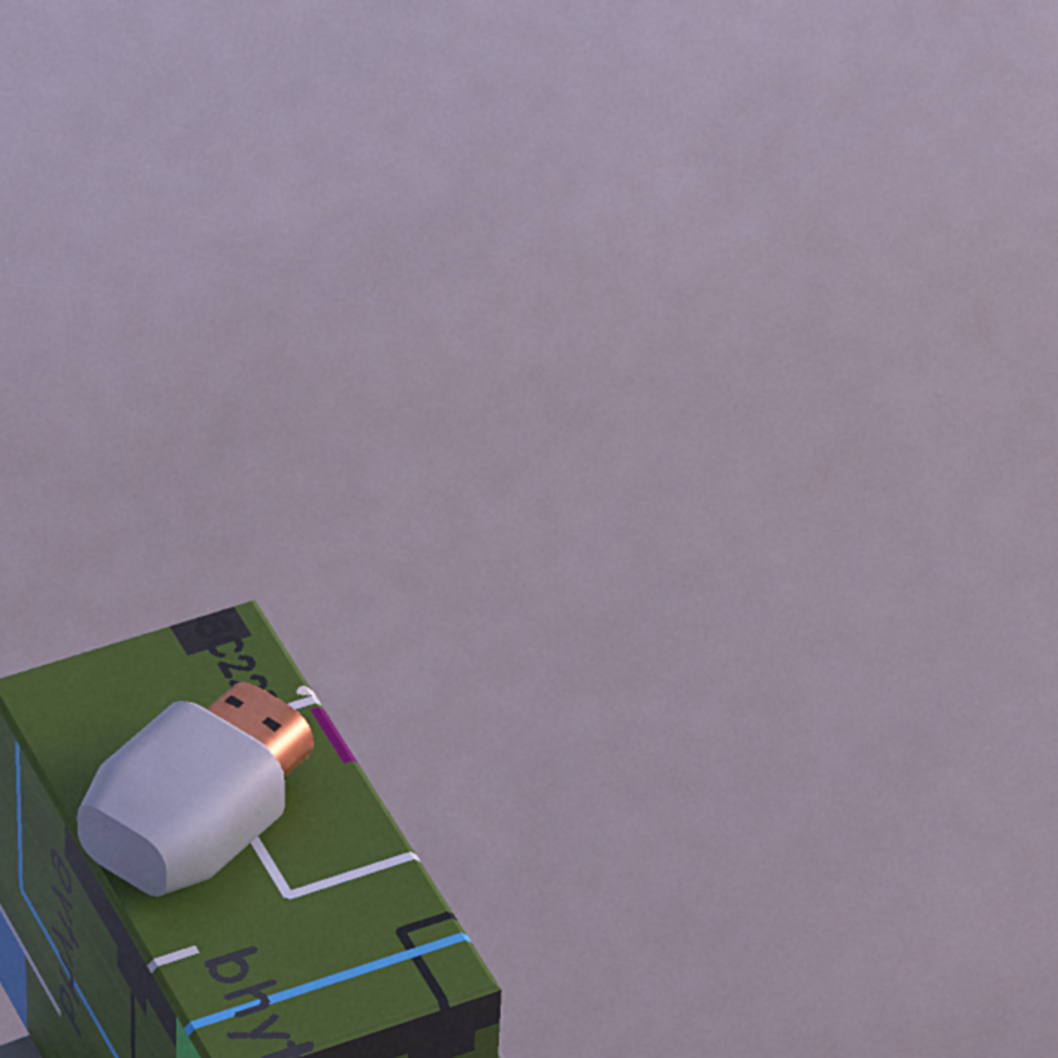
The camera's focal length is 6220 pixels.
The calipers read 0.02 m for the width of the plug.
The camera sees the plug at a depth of 0.789 m.
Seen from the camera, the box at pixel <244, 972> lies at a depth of 0.786 m.
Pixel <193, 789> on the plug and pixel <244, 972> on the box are 0.024 m apart.
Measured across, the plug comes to 0.02 m.
